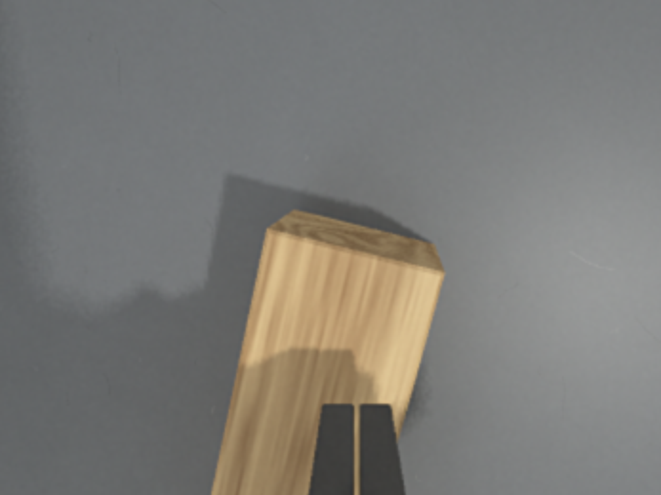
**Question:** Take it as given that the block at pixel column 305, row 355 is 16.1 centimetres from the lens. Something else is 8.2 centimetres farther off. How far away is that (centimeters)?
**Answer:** Going by the figure you gave, it's 24.3 centimetres.

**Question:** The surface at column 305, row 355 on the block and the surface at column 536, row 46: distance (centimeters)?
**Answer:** The 3D distance between the surface at column 305, row 355 on the block and the surface at column 536, row 46 comes to 10.7 centimetres.

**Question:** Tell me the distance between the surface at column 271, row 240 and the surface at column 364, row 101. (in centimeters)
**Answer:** The distance from the surface at column 271, row 240 to the surface at column 364, row 101 is 6 centimetres.

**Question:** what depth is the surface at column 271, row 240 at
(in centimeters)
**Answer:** The distance between the lens and the surface at column 271, row 240 is 15.7 centimetres.

